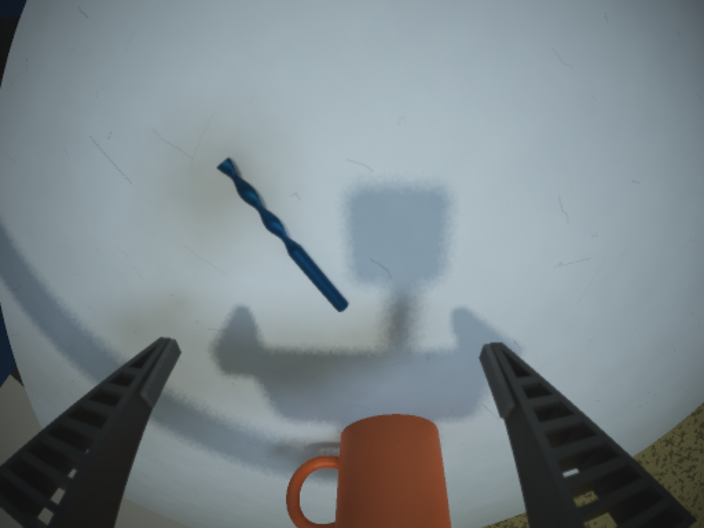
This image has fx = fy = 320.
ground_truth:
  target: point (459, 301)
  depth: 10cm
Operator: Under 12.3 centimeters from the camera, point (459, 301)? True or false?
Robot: True.
